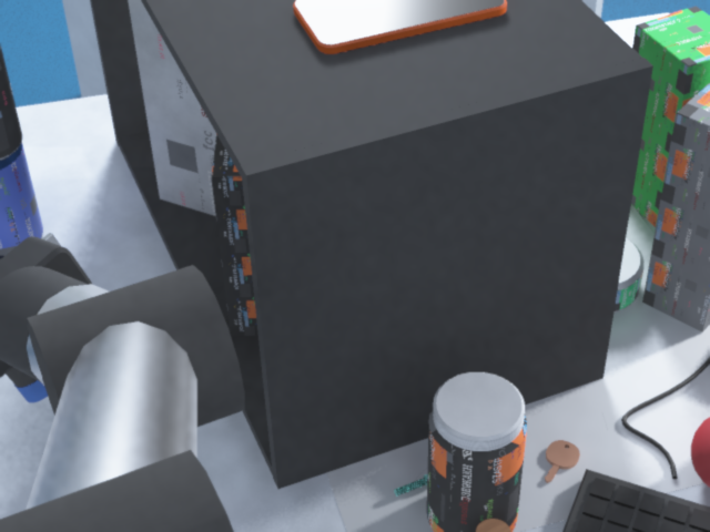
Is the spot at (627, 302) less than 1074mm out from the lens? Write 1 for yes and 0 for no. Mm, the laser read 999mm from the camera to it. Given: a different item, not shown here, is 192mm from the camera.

1

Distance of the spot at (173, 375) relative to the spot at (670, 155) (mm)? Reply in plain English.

It comes to 462mm.

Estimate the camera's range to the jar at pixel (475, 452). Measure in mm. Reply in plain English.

776mm from the camera.

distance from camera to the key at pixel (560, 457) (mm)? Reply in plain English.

895mm.

